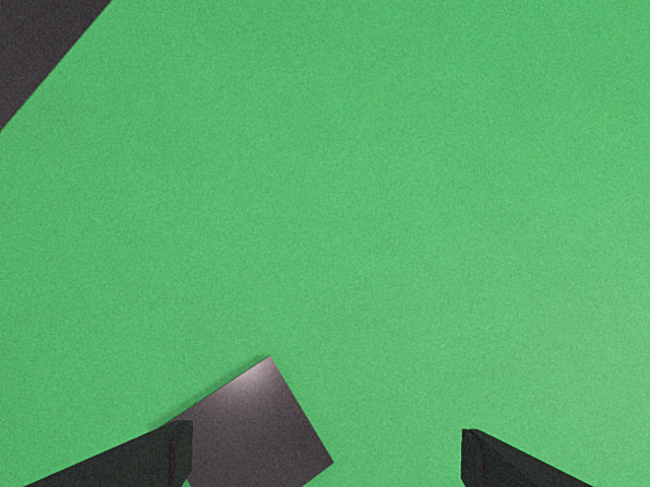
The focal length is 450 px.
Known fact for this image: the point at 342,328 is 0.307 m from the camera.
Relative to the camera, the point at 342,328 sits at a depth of 0.307 m.
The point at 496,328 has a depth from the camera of 0.328 m.
